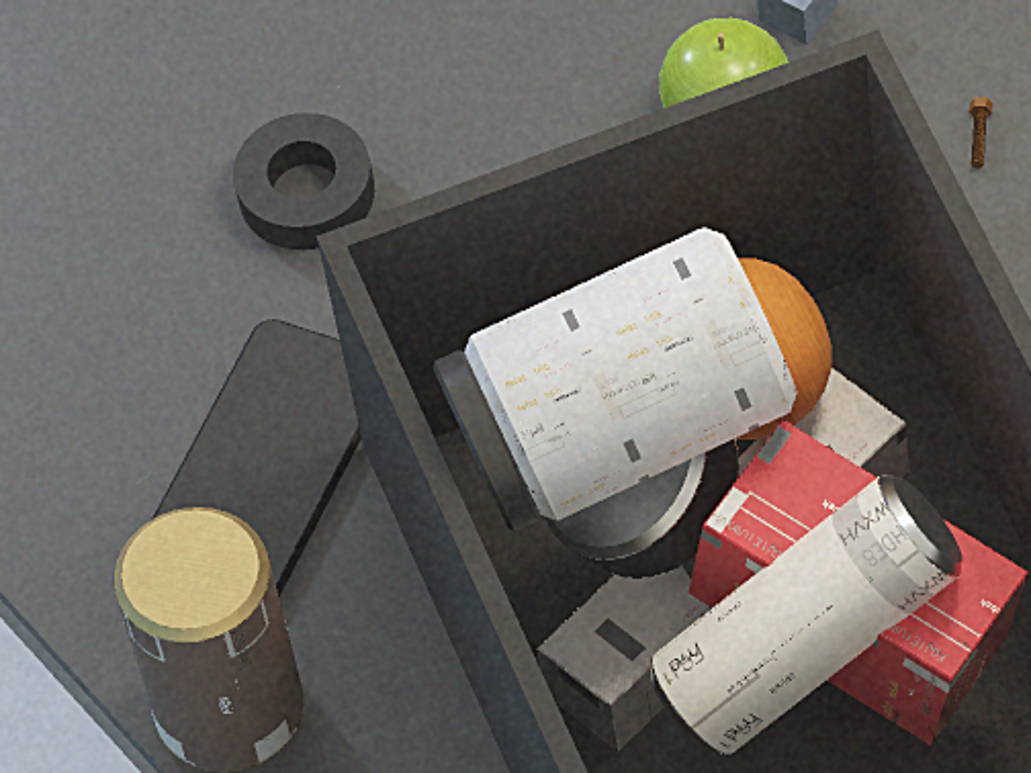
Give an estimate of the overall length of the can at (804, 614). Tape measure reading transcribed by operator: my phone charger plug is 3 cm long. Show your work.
Distance ≈ 242.6 cm
Opposite edges: (673, 719), (935, 513)
Span in pixels = sqrt((935 - 673)^2 + (719 - 513)^2) = 333 px
Focal length ≈ 5830 px
Physical span = distance * span in pixels / focal length = 242.6 * 333 / 5830 = 13.9 cm
